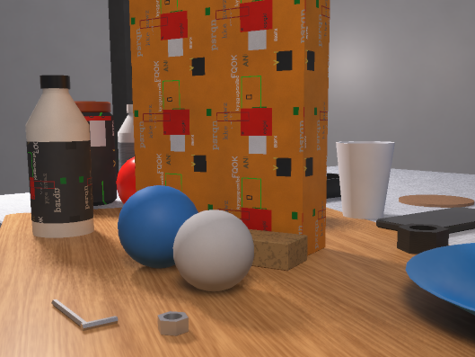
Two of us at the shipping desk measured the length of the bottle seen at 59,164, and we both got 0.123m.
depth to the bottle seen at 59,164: 0.435m.
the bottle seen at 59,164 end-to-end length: 0.123m.
